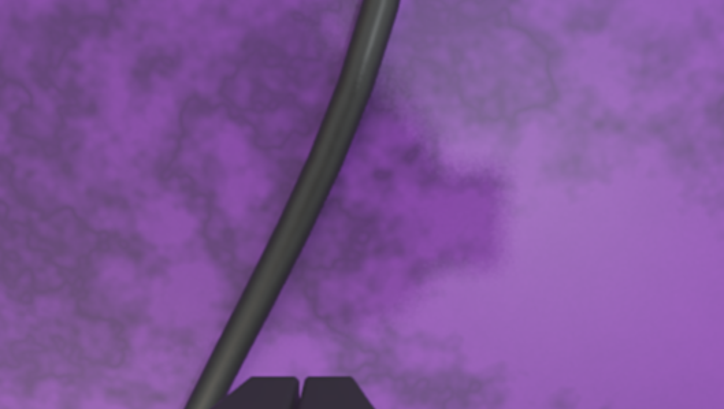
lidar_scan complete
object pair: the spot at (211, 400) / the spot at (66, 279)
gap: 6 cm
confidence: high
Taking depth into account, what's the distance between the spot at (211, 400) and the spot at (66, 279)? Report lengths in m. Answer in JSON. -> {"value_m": 0.06}
